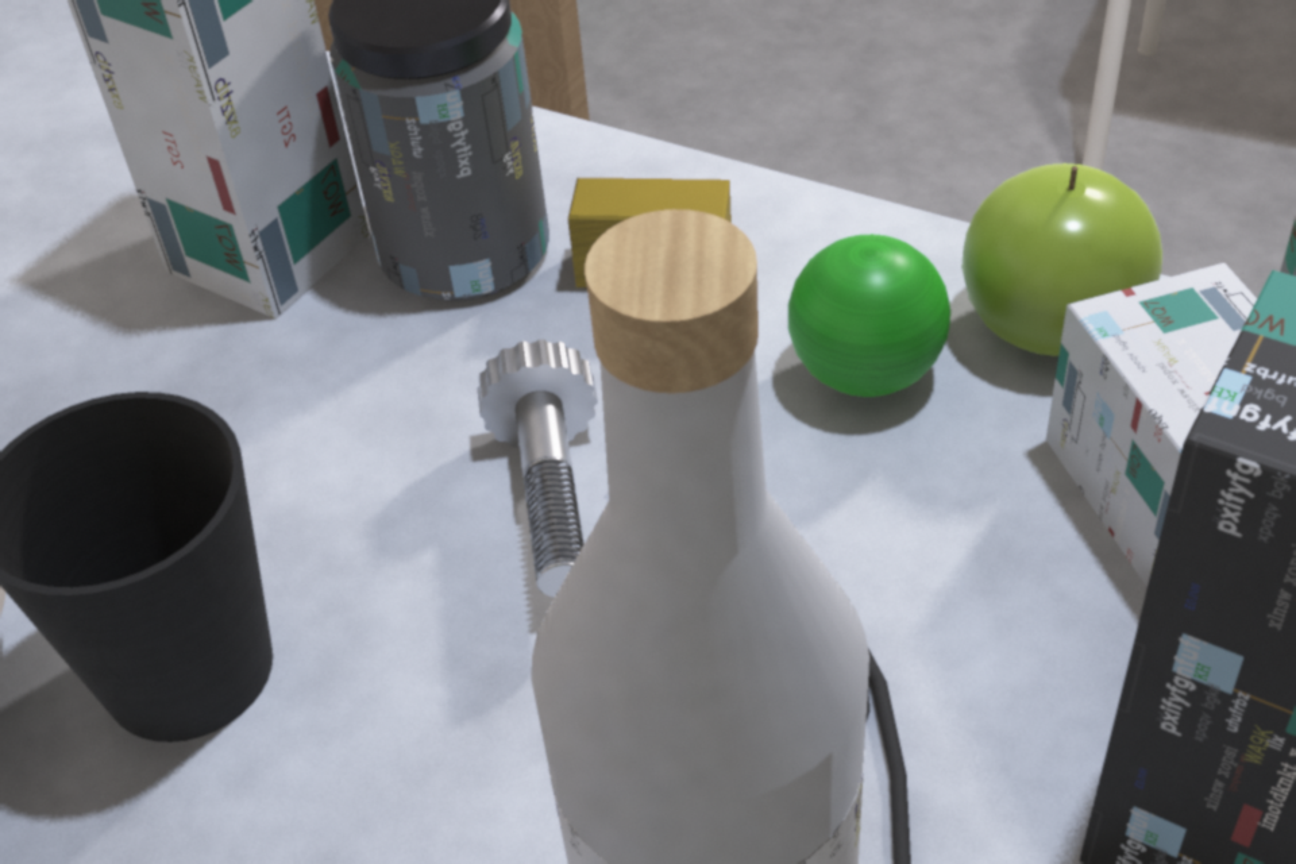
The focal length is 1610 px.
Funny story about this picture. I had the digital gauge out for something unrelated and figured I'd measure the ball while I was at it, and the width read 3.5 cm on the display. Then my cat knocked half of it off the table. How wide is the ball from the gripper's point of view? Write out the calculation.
Real size ≈ 3.5 cm (as stated)
So the width is 3.5 cm.
